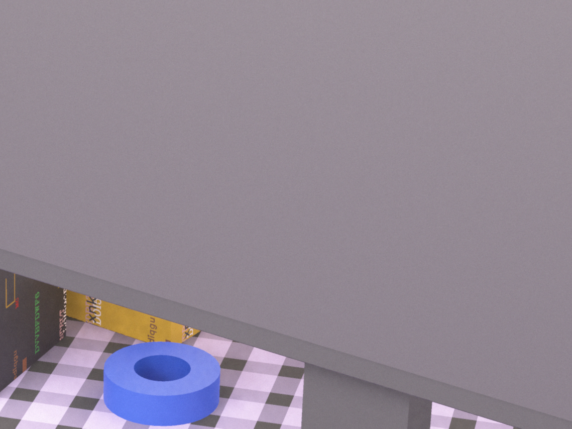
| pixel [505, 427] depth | 125.9 cm |
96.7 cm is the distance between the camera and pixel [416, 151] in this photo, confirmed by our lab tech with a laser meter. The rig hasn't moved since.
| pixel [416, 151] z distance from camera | 96.7 cm |
